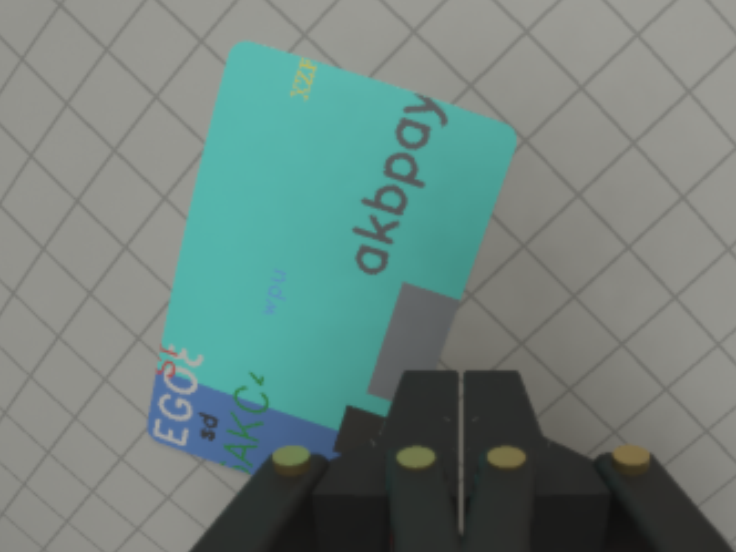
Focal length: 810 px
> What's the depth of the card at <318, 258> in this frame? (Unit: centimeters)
~15.1 cm.
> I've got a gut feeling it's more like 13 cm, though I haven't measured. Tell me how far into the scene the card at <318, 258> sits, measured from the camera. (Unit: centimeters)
~15.1 cm.
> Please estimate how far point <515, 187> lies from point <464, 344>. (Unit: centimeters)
~3.2 cm.
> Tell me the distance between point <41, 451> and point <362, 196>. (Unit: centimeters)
~9.8 cm.
